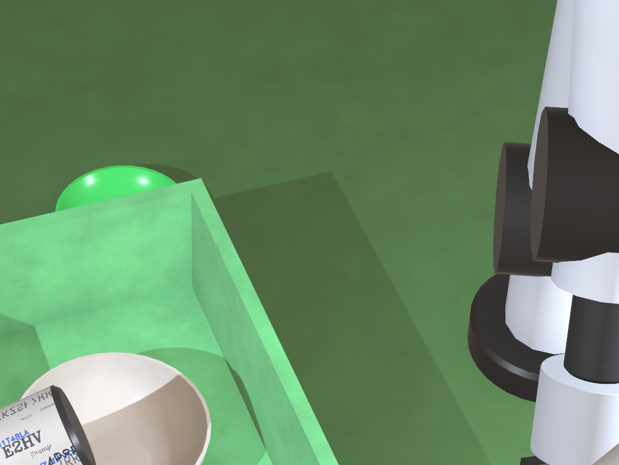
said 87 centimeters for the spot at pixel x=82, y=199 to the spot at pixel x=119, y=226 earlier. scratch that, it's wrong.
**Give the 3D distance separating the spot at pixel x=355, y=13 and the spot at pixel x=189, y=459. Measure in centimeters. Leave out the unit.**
62

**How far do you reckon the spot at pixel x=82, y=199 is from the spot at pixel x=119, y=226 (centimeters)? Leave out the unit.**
15

